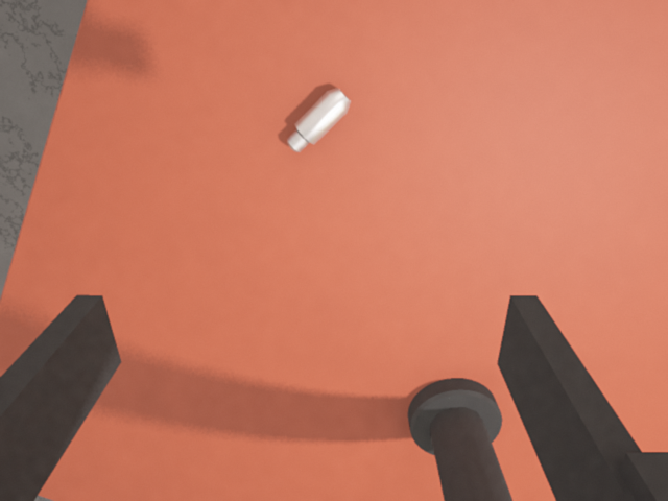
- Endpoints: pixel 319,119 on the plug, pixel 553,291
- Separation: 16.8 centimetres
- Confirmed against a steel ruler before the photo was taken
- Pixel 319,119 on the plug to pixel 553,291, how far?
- 16.8 centimetres, going by the figure you gave.
